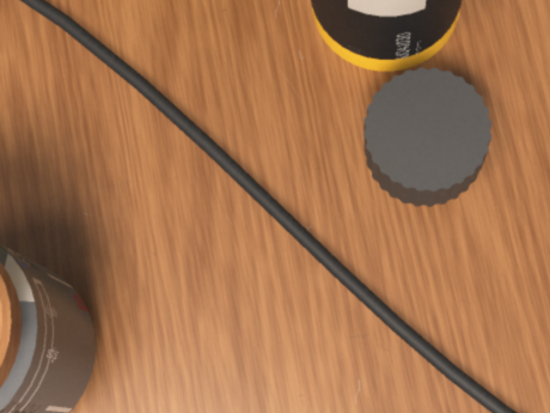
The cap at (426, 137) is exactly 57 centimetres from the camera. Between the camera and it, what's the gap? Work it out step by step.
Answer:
Depth = 57.0 cm, as given
There's nothing to calculate: the depth is 57.0 cm.
